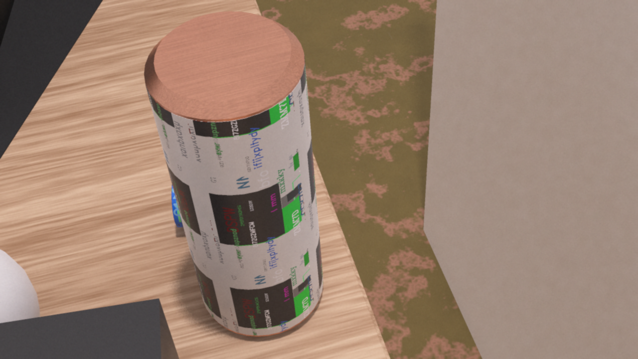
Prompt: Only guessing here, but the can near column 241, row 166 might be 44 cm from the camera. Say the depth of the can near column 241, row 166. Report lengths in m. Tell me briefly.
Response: Estimated at 0.287 m.

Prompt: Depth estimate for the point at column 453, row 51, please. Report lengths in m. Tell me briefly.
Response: Somewhere near 1.119 m.

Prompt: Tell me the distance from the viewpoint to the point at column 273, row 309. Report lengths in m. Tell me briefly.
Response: Roughly 0.351 m.

